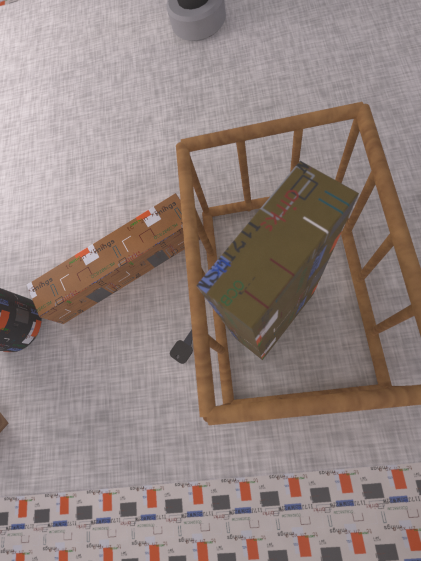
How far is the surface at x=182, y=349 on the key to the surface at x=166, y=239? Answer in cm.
11.9 cm
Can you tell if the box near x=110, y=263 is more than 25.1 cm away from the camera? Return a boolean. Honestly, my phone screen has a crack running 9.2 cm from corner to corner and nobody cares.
True.
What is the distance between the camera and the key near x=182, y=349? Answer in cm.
36.8 cm, roughly.
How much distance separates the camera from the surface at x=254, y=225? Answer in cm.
The camera is 17.7 cm from the surface at x=254, y=225.
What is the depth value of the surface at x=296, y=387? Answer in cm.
34.1 cm, roughly.
